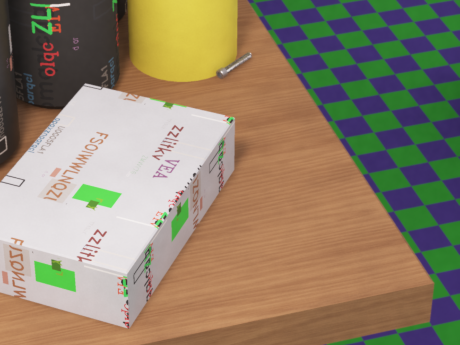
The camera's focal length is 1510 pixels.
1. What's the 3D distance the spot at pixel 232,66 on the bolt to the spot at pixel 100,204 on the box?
around 0.193m
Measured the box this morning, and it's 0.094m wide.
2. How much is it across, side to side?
0.094m
